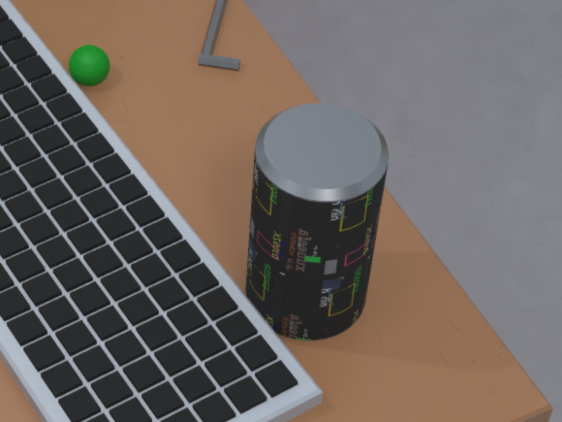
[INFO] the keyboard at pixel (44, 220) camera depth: 87.4 cm.
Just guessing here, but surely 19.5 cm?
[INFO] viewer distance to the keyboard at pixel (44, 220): 87.4 cm.
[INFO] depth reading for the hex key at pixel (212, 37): 99.3 cm.
